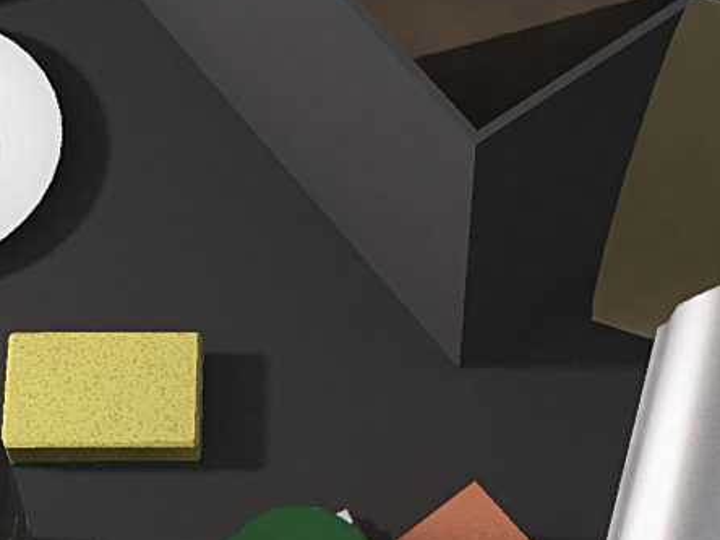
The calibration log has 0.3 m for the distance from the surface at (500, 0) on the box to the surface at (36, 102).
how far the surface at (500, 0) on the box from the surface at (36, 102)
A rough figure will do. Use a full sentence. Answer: The segment joining the surface at (500, 0) on the box and the surface at (36, 102) has a length of 0.3 m.
